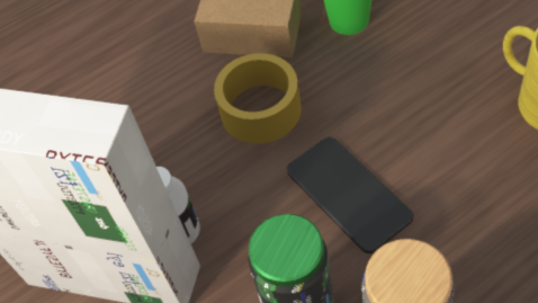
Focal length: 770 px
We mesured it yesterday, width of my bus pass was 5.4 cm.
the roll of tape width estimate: 9.2 cm.
